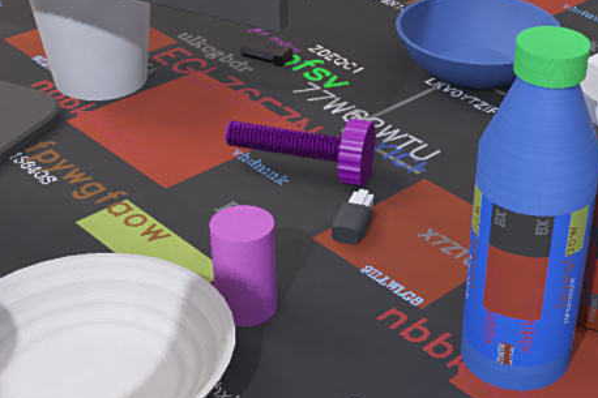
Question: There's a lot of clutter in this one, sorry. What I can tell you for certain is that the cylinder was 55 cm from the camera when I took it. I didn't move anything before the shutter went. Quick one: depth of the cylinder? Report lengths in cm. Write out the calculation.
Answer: Depth = 55.0 cm (from the question)
No estimate is needed, so the answer is 55.0 cm.
